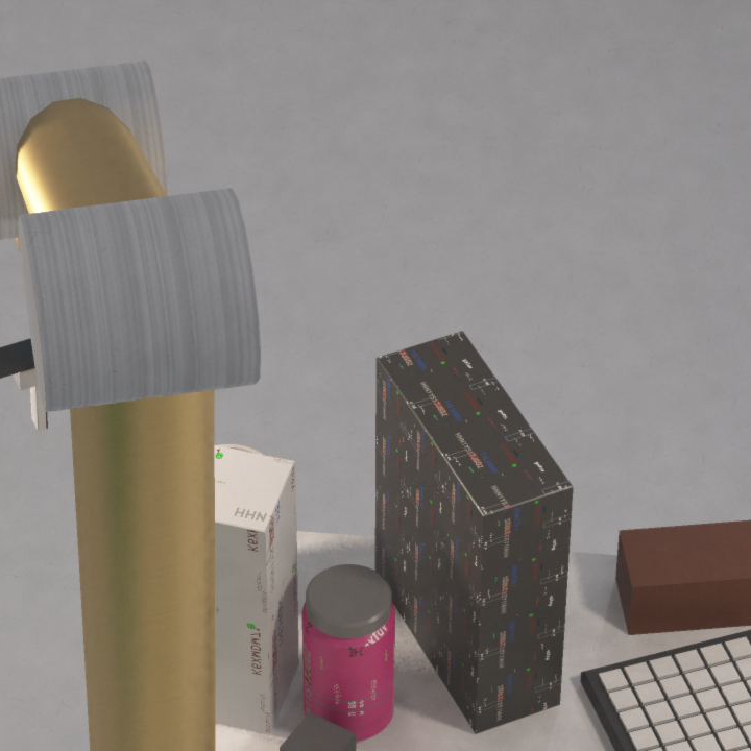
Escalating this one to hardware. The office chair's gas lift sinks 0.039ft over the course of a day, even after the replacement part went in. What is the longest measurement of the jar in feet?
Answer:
approx. 0.4ft
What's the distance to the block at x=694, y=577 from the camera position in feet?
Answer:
approx. 8ft
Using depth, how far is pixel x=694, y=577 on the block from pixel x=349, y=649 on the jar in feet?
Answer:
approx. 0.9ft
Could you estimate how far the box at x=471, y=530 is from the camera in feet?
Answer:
approx. 7.5ft
